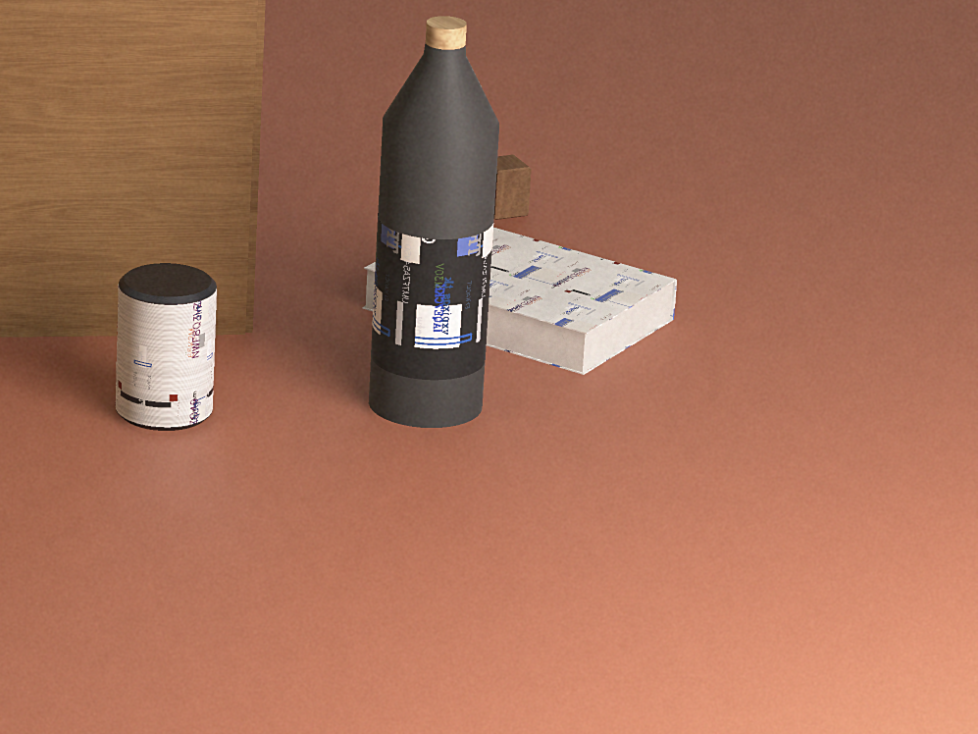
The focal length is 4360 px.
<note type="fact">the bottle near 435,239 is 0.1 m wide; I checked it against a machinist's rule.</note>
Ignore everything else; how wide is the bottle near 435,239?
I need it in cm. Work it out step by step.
Real size ≈ 10.0 cm, as given
So the width is 10.0 cm.
